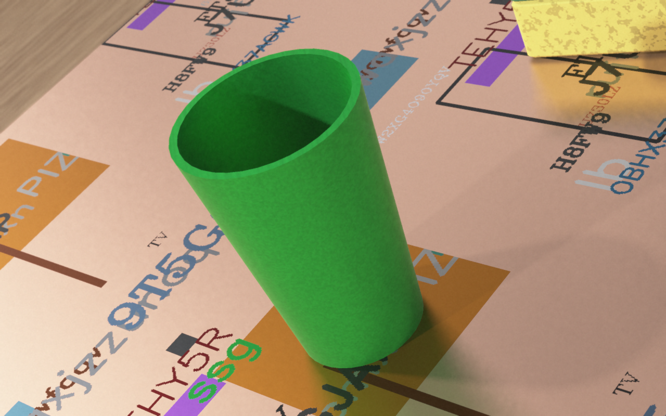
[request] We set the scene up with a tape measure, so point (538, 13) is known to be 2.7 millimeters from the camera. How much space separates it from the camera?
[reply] Roughly 587 millimeters. The 2.7 millimeters figure must have the wrong number or unit.
